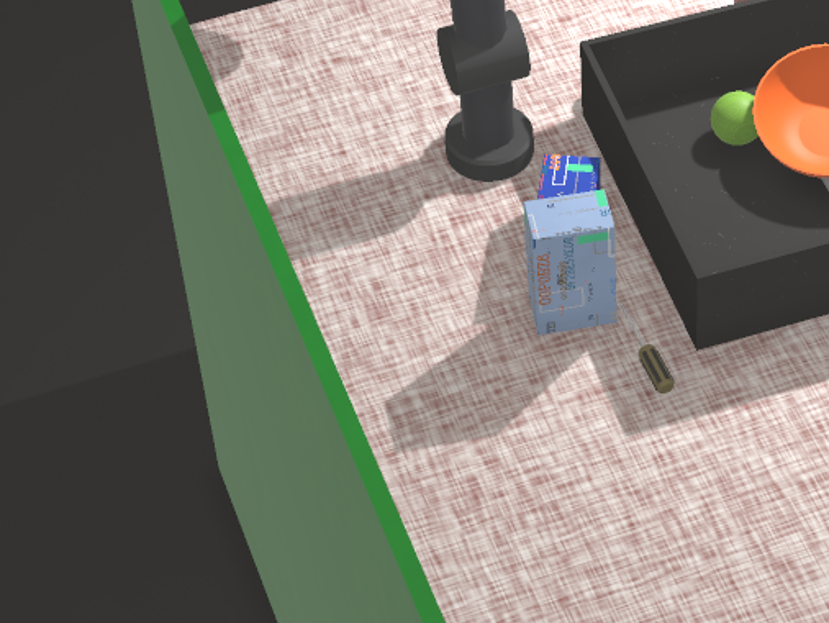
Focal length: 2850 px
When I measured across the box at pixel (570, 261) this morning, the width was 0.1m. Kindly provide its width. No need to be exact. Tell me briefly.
The width across the box at pixel (570, 261) works out to 0.1m.
